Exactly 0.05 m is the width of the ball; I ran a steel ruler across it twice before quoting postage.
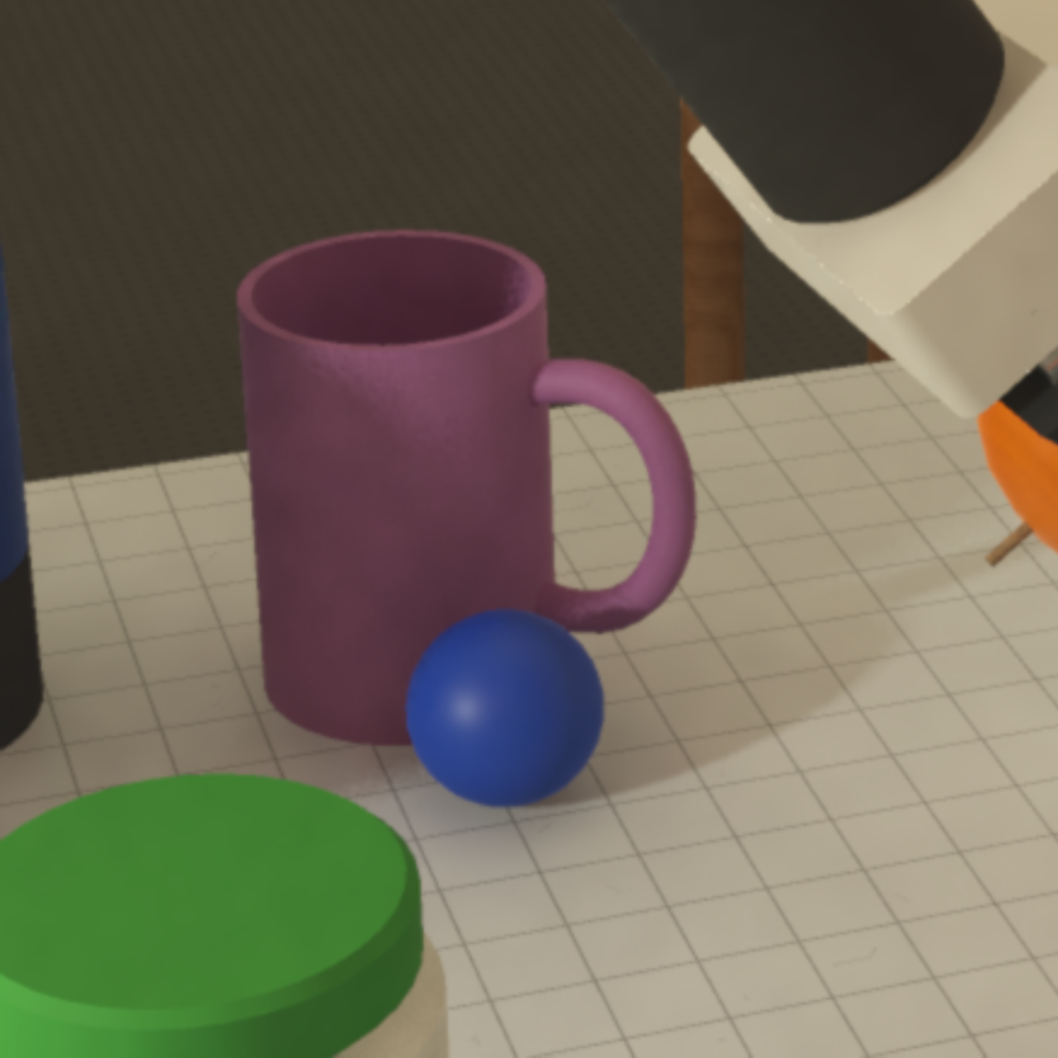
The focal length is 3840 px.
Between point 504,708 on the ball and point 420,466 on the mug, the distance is 0.07 m.
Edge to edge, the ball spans 0.05 m.
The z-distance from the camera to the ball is 0.99 m.
